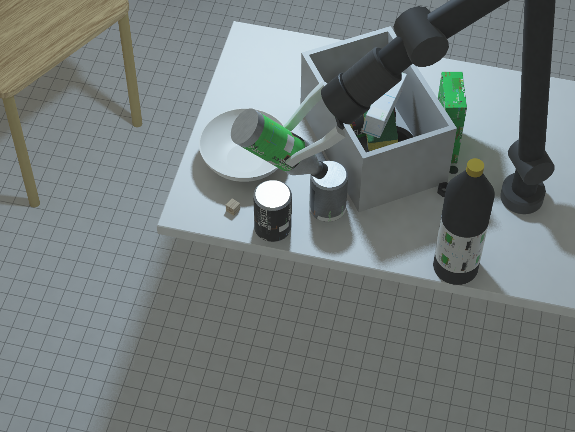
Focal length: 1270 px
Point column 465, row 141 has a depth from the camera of 8.7ft.
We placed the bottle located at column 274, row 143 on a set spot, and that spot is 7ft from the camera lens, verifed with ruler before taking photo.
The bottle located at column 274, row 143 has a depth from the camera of 7ft.
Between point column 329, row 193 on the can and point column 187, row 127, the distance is 3.9ft.
